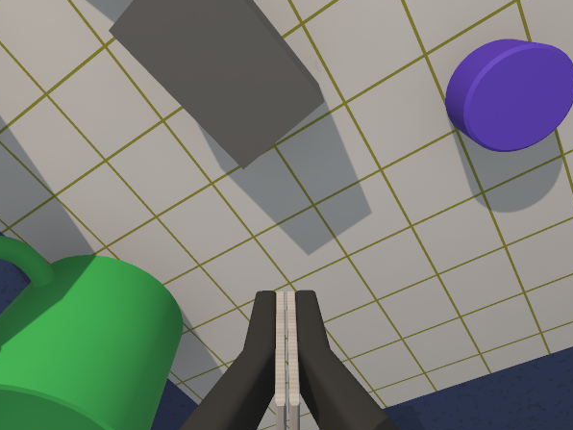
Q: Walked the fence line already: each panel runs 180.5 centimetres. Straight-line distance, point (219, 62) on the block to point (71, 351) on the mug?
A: About 12.4 centimetres, straight-line.
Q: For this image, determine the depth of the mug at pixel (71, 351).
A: About 14.6 centimetres from the camera.
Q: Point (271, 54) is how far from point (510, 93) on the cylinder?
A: I get 8.5 centimetres.
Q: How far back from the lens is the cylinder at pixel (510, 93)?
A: I'd say 13.1 centimetres.
